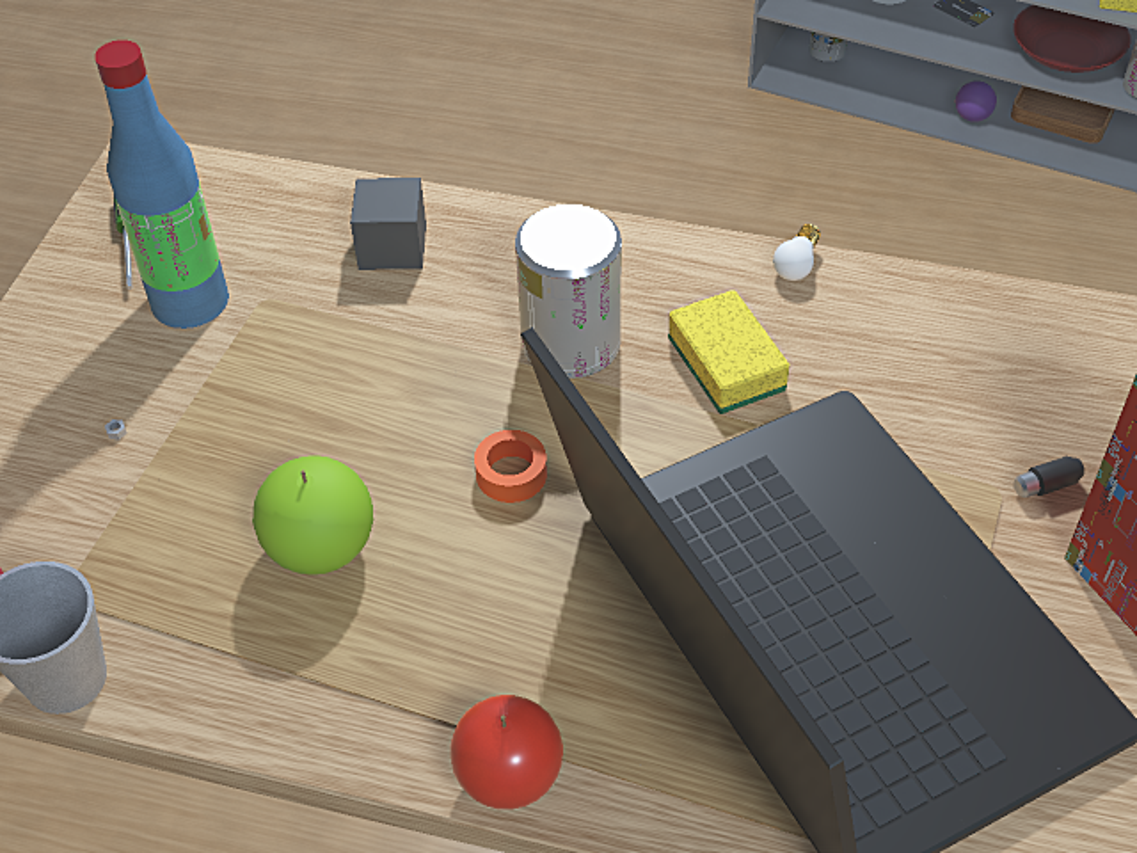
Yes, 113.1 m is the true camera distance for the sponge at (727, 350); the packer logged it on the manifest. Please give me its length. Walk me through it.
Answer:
113.1 m can't be right, so I'll go by the picture.
Depth ~ 113.1 cm
Endpoints: (696, 303), (760, 399)
Size in pixels = sqrt((760 - 696)**2 + (399 - 303)**2) = 115 px
Focal length ~ 1550 px
Real size = depth * size in pixels / focal length = 113.1 * 115 / 1550 = 8.4 cm
